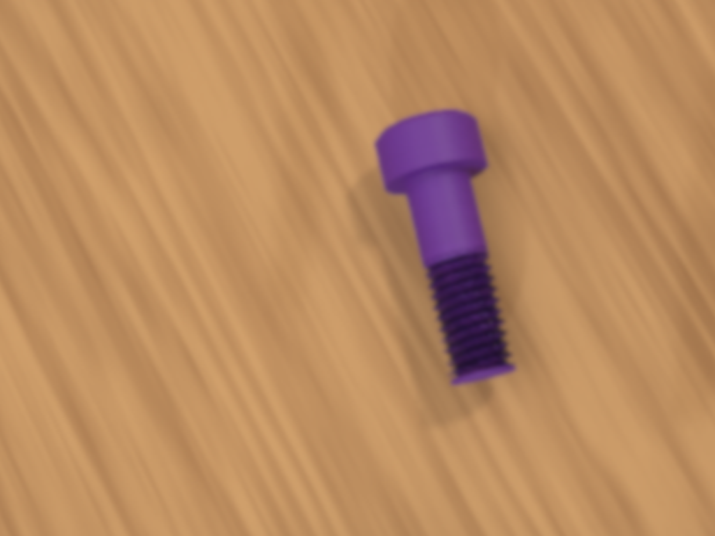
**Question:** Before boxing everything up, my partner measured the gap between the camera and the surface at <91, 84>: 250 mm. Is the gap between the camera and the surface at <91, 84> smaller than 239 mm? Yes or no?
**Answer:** no

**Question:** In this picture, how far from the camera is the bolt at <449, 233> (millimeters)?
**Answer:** about 213 mm

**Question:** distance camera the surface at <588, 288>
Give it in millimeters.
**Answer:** about 225 mm

